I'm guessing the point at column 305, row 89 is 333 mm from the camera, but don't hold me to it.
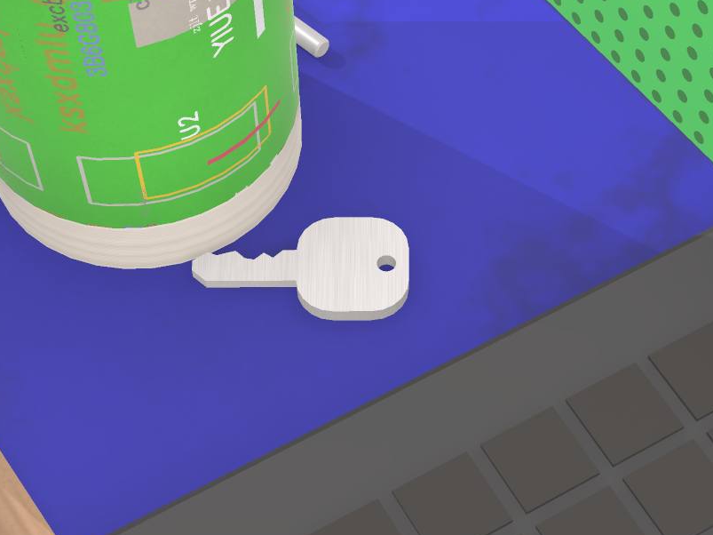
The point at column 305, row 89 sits 372 mm from the camera.
